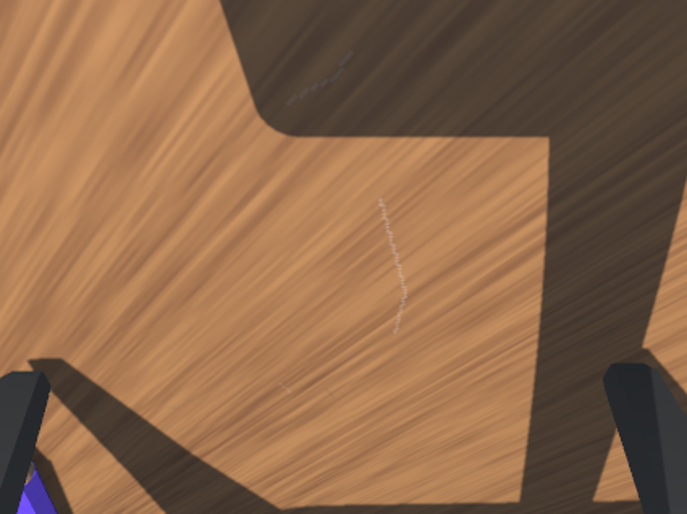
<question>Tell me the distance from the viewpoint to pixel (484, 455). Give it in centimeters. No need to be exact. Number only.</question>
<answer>13</answer>
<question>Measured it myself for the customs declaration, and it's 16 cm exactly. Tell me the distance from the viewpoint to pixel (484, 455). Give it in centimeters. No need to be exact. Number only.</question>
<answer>16</answer>
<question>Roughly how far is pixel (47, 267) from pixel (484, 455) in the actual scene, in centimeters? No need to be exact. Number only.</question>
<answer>11</answer>
